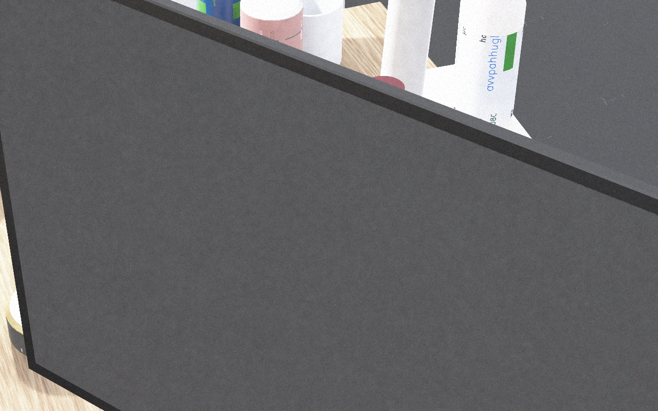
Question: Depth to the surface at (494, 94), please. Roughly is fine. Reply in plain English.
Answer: Seen from the camera, the surface at (494, 94) lies at a depth of 57 inches.

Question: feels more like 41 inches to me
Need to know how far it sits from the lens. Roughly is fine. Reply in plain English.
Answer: The camera sees the surface at (494, 94) at a depth of 57 inches.

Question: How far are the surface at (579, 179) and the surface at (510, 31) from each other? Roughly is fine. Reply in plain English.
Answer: From the surface at (579, 179) to the surface at (510, 31) it is 31 inches.

